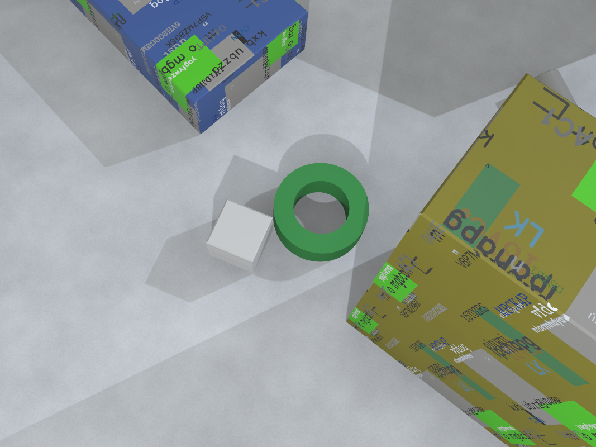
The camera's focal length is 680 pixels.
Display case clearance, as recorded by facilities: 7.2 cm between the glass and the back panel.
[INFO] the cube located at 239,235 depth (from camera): 36.9 cm
